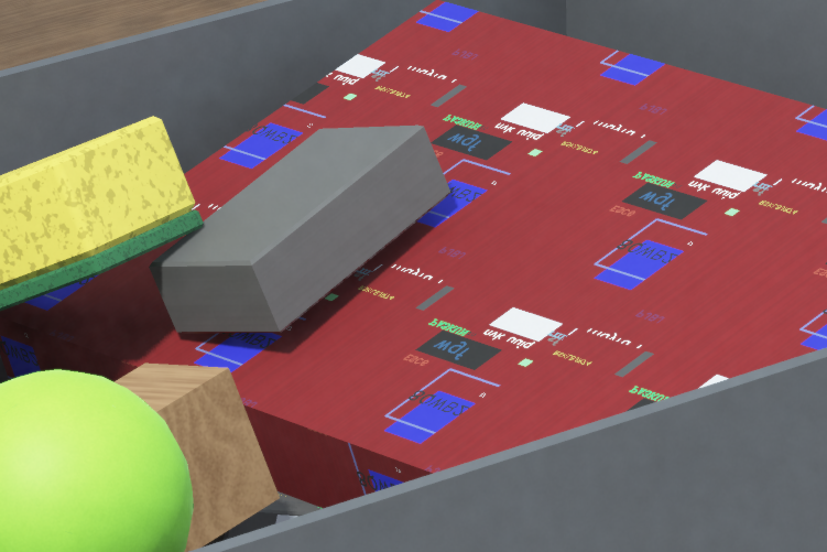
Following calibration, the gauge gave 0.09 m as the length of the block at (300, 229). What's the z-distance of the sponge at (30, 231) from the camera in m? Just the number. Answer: 1.87
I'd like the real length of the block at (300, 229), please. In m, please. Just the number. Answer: 0.09
